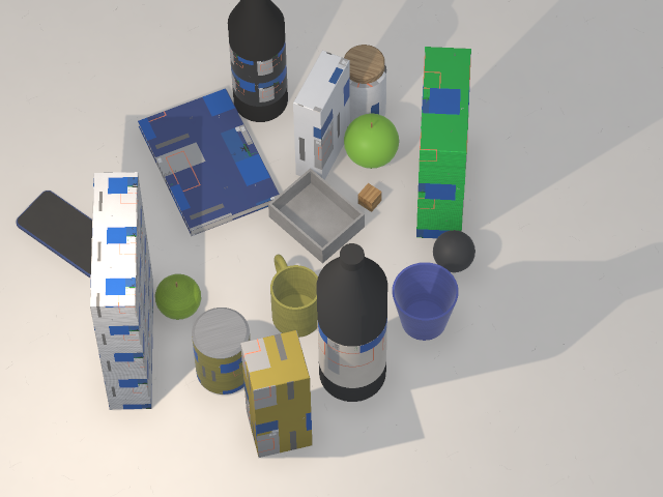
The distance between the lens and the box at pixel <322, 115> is 3.38 m.
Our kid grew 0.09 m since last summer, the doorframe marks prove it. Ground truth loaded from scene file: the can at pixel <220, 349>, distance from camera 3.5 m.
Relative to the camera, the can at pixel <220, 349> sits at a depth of 3.5 m.
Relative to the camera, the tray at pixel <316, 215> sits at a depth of 3.74 m.
